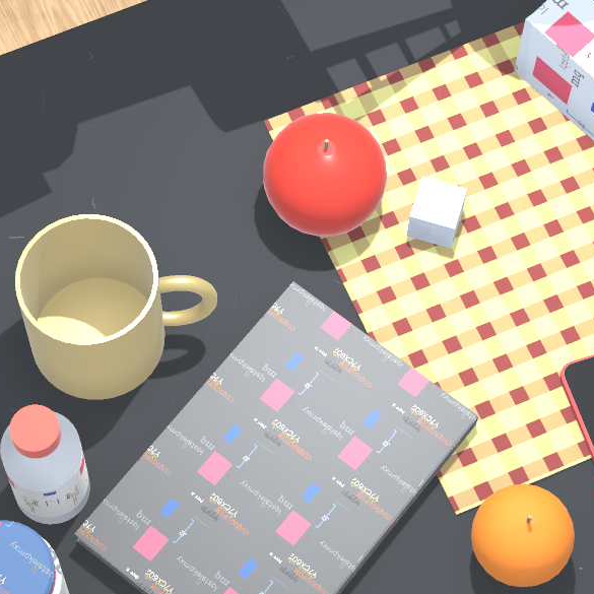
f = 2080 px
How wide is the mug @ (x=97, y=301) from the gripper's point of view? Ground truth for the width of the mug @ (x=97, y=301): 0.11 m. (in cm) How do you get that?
True span ≈ 11.0 cm (from the question)
There's nothing to calculate: the width is 11.0 cm.
